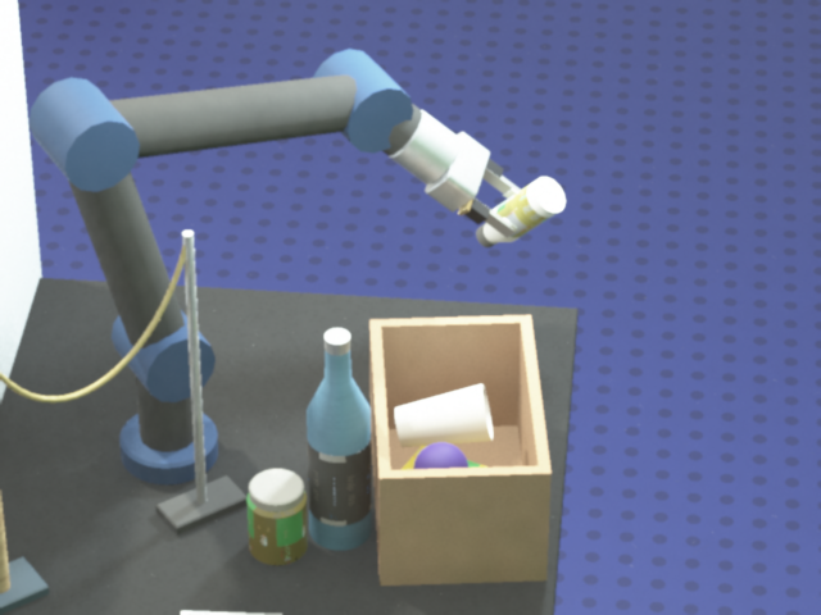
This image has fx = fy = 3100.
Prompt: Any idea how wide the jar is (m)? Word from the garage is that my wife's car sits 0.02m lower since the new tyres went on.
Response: 0.07

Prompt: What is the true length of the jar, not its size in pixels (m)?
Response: 0.12

